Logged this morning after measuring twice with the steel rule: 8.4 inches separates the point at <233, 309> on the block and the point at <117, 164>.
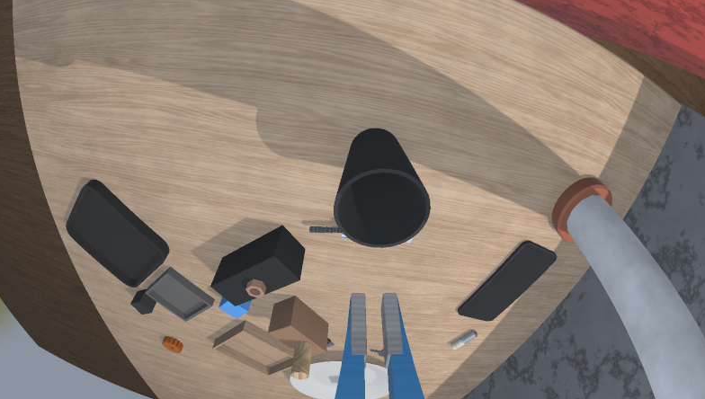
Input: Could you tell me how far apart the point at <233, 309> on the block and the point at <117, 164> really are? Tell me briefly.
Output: 8.4 inches
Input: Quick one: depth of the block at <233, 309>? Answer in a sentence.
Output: That's 13.9 inches.
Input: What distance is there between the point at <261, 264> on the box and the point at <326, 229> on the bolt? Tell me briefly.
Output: Straight line: 2.7 inches.
